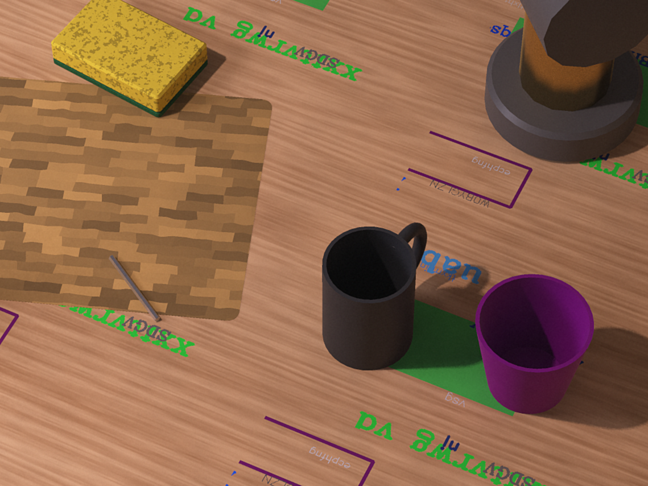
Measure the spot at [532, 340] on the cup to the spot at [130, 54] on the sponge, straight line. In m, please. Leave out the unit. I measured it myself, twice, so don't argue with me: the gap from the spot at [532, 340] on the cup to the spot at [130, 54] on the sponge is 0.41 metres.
0.41

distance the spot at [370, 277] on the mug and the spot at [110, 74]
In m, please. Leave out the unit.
0.29

